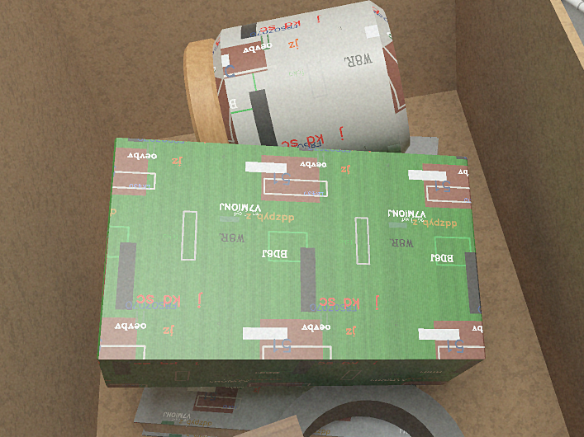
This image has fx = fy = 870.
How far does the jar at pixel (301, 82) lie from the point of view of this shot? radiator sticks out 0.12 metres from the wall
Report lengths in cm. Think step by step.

True span ~ 6.7 cm
Opposite edges: (279, 18), (305, 147)
Span in pixels = sqrt((305 - 279)**2 + (147 - 18)**2) = 132 px
Distance from the camera = focal length * true span / span in pixels = 870 * 6.7 / 132 = 44.2 cm
